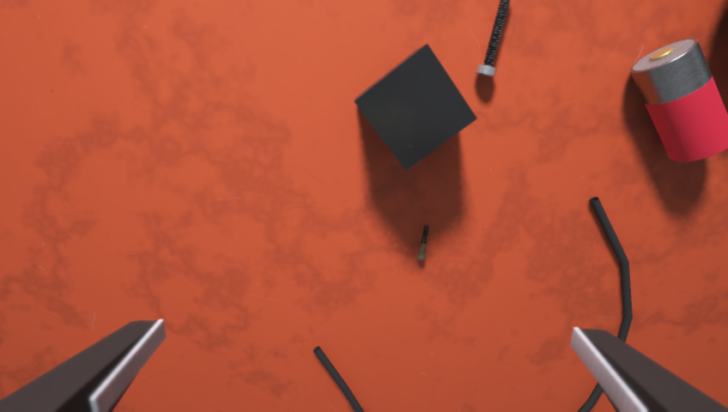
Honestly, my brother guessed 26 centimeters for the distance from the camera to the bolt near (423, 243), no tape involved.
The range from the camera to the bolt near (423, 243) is 21.9 centimeters.
